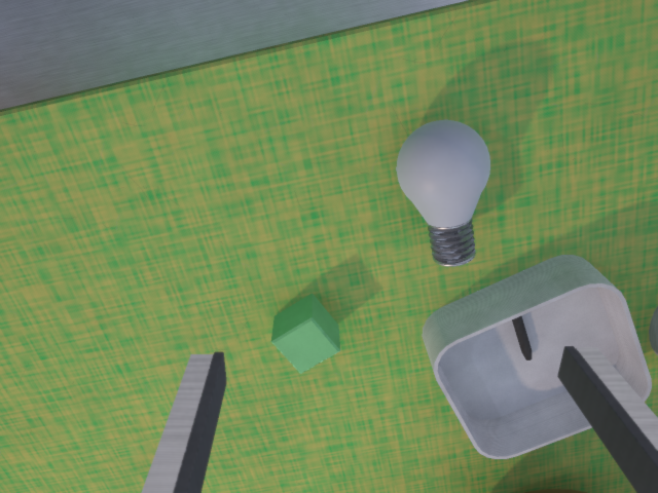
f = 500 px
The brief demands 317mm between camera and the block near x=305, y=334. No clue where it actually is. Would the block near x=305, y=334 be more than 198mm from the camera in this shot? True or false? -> True.
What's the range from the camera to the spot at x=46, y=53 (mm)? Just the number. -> 1055
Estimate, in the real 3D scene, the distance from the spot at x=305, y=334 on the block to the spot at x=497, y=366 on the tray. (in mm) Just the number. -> 149
